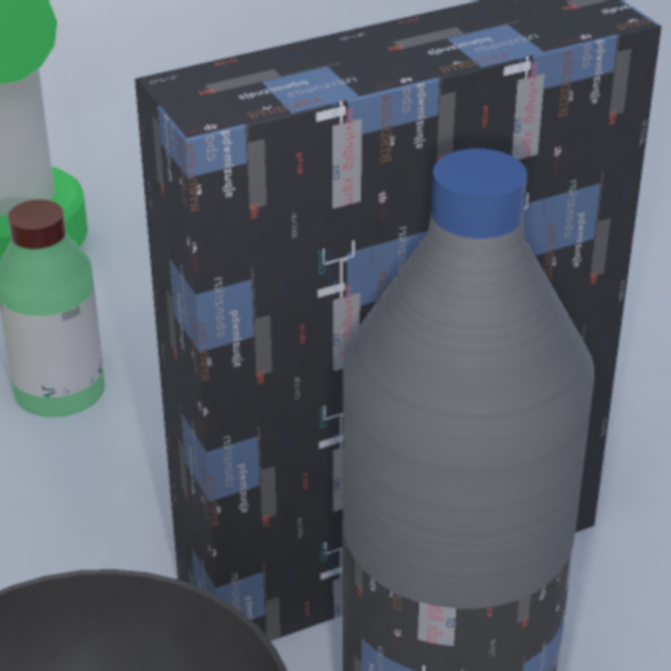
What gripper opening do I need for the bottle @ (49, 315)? 5.2 cm
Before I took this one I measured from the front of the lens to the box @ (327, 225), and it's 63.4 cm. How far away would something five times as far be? 317 cm
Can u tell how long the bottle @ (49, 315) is 12.7 cm
